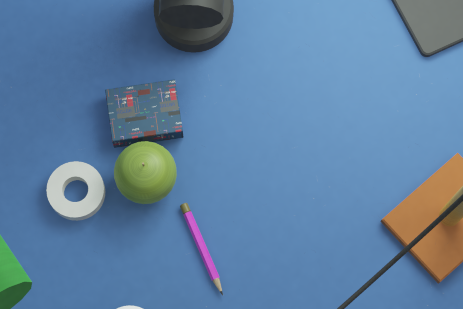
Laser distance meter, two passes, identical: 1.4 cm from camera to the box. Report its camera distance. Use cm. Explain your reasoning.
1.4 cm can't be right, so I'll go by the picture.
Real size: about 8.6 cm
Opposite edges: (109, 118), (179, 108)
Size in the image = sqrt((179 - 109)^2 + (118 - 108)^2) = 71 px
Focal length: about 1160 px
Depth = focal length * real size / size in the image = 1160 * 8.6 / 71 = 140.5 cm
